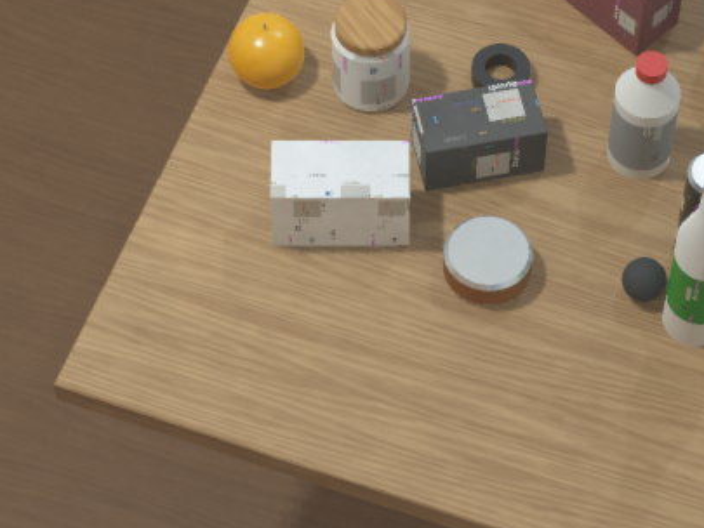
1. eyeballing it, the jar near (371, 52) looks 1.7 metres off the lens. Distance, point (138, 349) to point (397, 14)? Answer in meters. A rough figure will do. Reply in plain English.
Looks like 0.4 metres.
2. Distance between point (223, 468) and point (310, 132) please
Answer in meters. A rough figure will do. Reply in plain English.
Around 0.6 metres.
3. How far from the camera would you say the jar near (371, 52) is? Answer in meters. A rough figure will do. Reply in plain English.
Its depth is about 2.4 metres.
